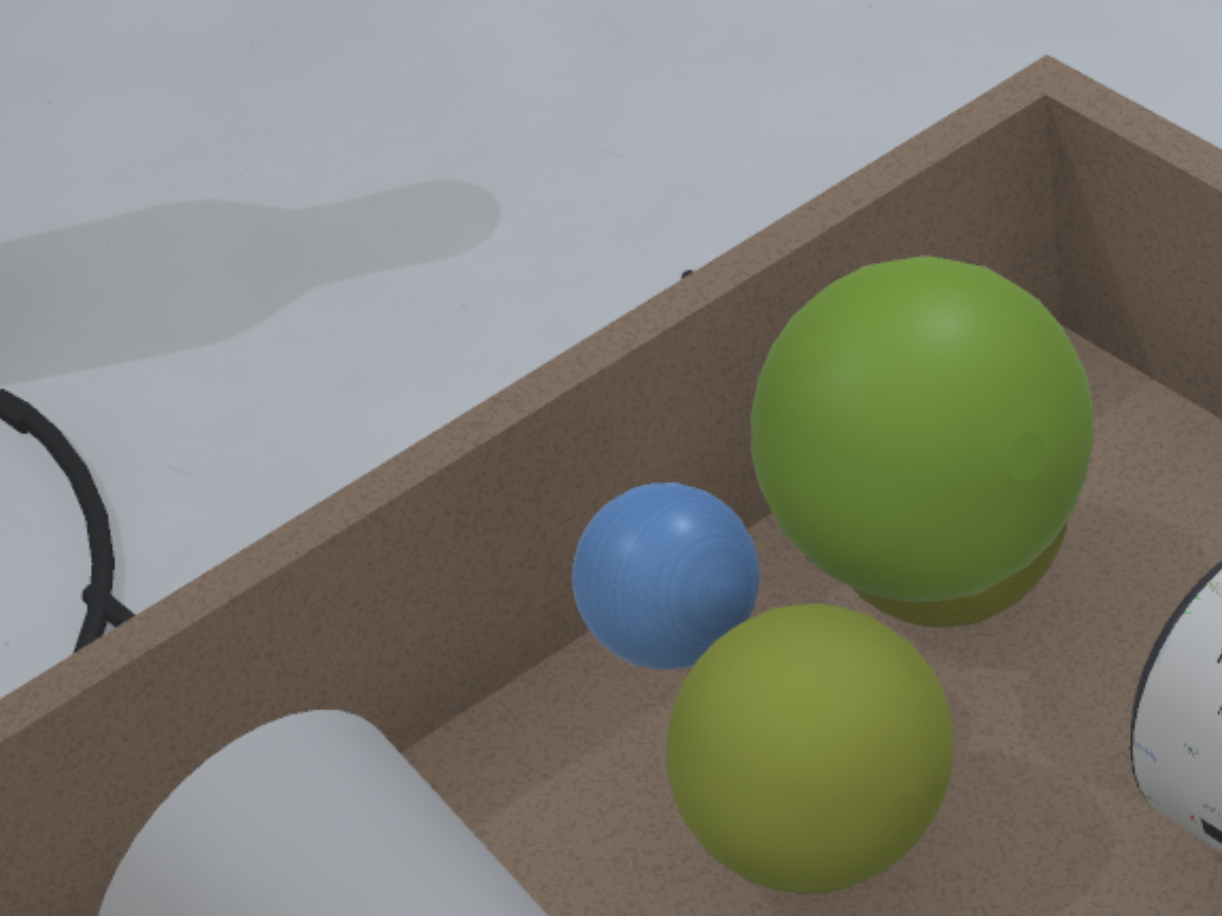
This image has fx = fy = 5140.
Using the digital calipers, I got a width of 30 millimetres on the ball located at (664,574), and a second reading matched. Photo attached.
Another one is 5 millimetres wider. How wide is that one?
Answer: 35 millimetres
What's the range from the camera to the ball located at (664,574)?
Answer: approx. 828 millimetres
